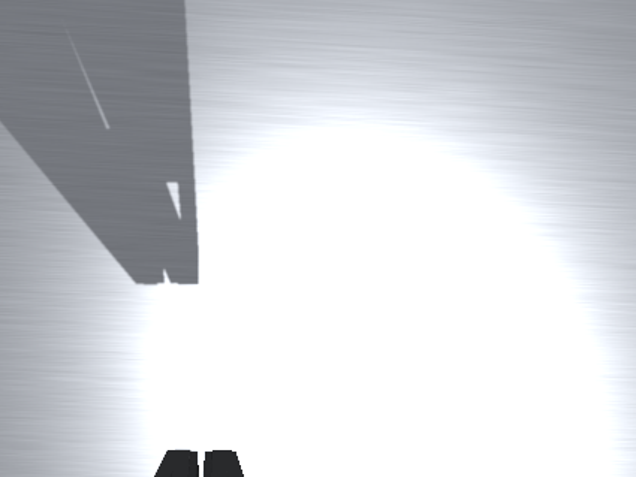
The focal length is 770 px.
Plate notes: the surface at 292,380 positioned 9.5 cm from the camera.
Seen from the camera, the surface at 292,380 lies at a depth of 9.5 cm.
